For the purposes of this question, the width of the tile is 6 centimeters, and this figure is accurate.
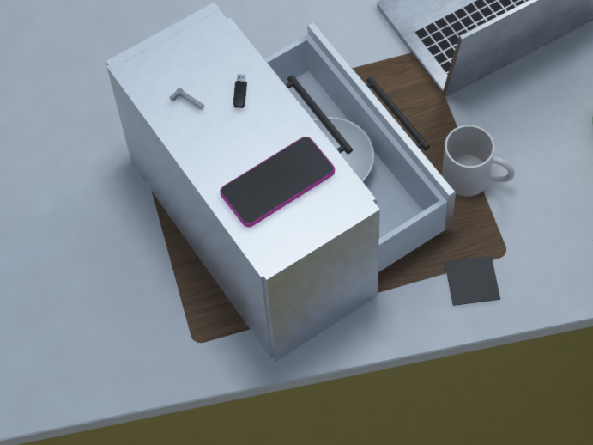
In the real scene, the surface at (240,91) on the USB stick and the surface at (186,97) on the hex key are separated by 6 centimeters, point to point.
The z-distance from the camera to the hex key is 177 centimeters.
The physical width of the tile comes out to 6 centimeters.
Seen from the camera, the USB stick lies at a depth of 177 centimeters.
